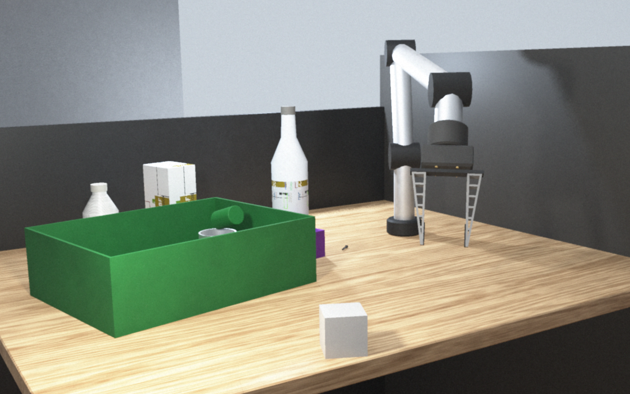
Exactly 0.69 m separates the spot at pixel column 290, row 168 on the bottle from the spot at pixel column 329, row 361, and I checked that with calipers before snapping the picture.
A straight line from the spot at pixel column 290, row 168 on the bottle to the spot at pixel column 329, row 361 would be 0.69 m long.
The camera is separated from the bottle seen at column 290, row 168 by 1.724 m.
